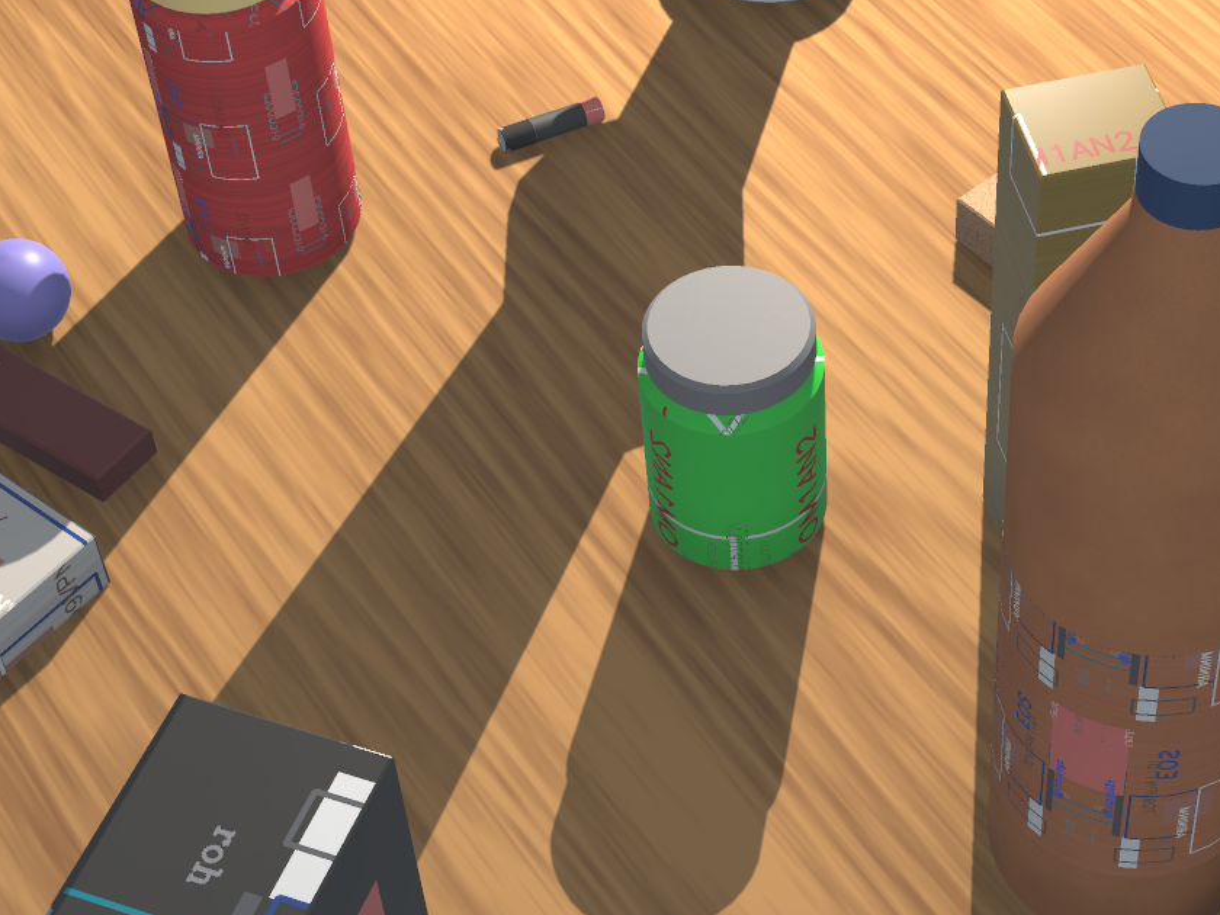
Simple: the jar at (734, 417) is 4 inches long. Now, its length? 4 inches.
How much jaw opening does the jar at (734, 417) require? 2 inches.
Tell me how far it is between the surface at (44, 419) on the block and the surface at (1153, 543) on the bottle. 17 inches.
